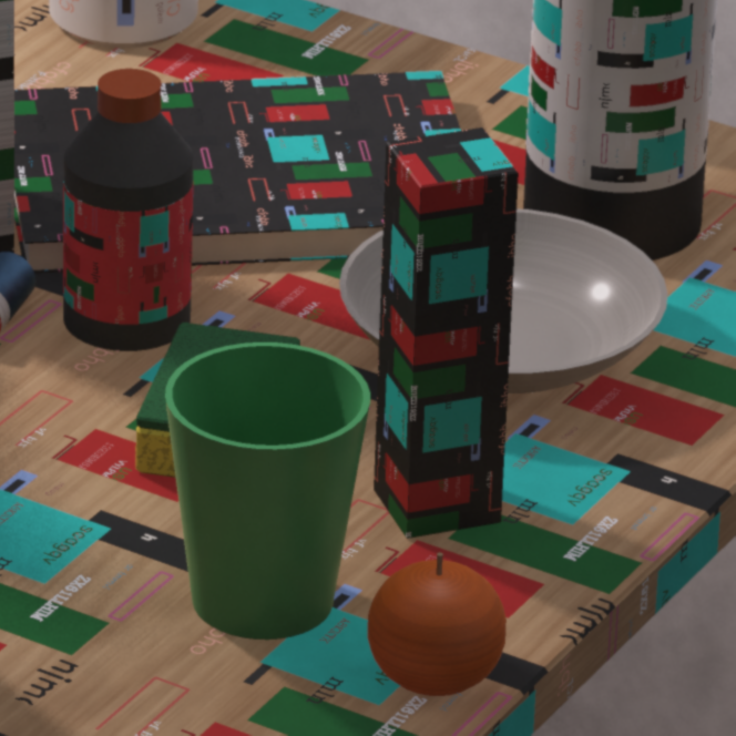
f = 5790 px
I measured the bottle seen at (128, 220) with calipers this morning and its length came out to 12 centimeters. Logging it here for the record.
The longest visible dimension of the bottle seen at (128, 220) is 12 centimeters.
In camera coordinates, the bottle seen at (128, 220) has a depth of 239 centimeters.
